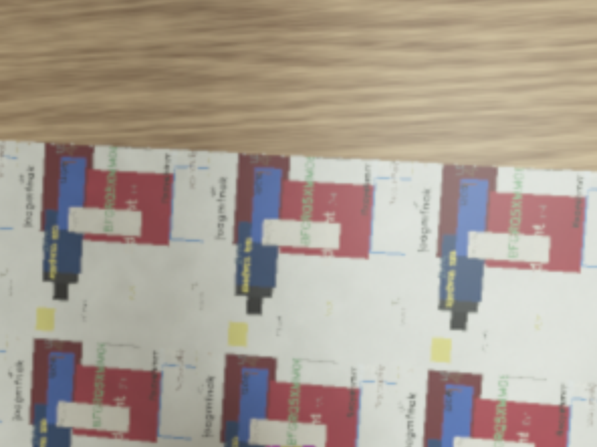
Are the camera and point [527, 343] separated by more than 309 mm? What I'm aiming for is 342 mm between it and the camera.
no
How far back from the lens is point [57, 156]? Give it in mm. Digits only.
276
